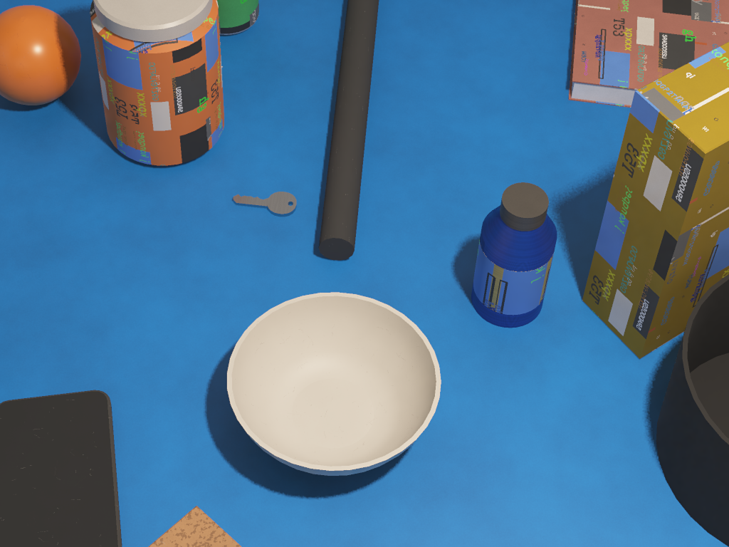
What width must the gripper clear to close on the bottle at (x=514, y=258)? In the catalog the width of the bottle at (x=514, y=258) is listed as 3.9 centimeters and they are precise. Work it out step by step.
Real span ≈ 3.9 cm (from the question)
There's nothing to calculate: the width is 3.9 cm.
